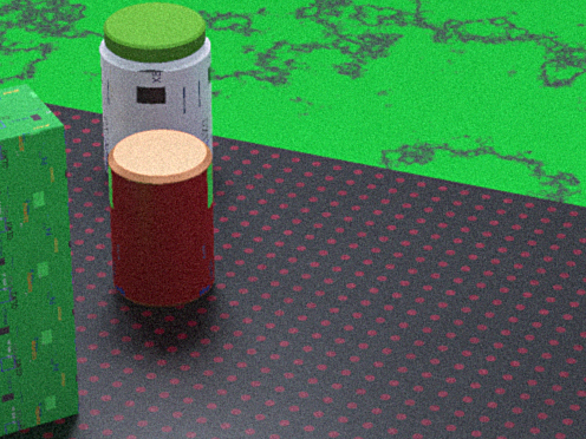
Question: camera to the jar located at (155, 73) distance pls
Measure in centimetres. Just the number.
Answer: 186

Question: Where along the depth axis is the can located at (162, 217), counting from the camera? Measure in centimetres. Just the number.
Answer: 174

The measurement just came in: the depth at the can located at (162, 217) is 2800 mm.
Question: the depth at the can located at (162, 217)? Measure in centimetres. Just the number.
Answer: 280

